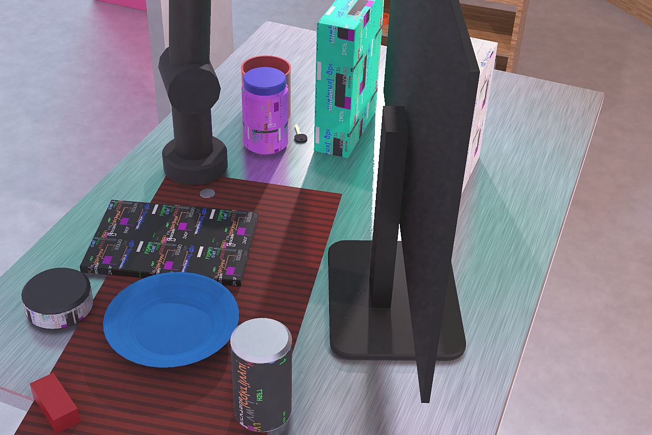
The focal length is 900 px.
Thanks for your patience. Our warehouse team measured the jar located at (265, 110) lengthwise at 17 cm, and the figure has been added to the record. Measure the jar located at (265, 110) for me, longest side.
17 cm
